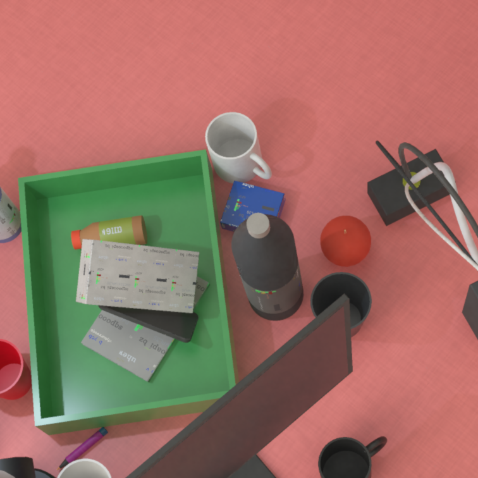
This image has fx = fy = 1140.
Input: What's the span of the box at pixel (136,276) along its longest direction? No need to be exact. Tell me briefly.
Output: Somewhere around 0.2 metres.
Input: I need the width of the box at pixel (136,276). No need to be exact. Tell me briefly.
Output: Around 0.1 metres, I'd say.
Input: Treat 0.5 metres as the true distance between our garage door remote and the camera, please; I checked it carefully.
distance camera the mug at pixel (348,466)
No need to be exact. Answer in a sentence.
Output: The depth is 1.7 metres.
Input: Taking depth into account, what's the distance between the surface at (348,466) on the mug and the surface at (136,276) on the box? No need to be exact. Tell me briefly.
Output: 0.4 metres or so.
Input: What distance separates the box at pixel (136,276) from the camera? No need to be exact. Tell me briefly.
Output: About 1.7 metres.
